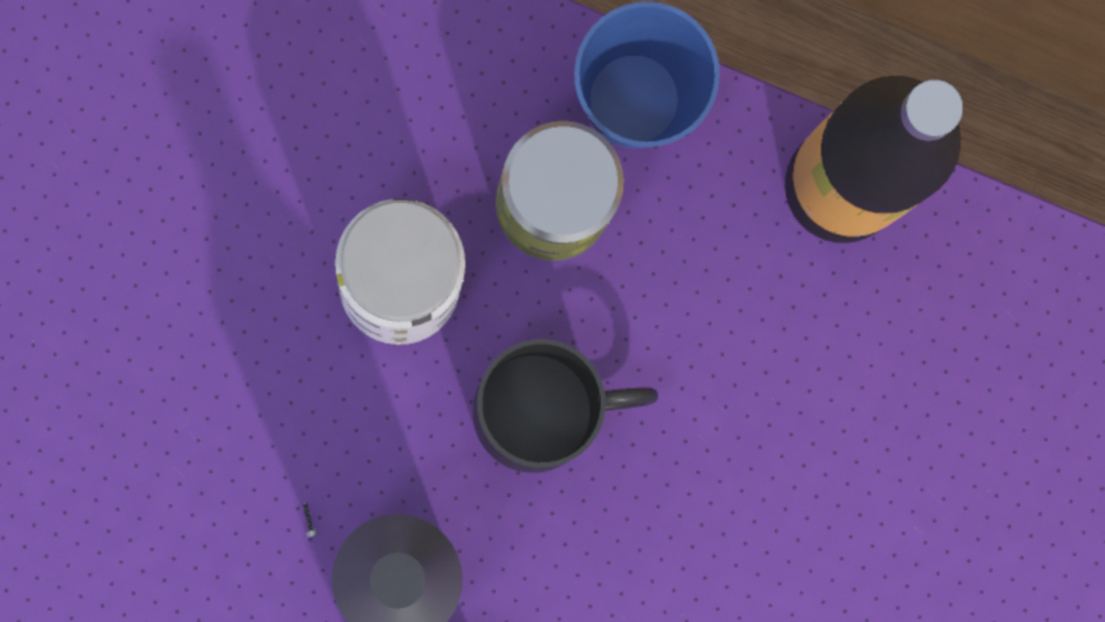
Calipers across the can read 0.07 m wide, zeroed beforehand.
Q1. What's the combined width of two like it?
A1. Going by the figure you gave, it's 0.14 m.

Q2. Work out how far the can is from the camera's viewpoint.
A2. The depth is 1.65 m.

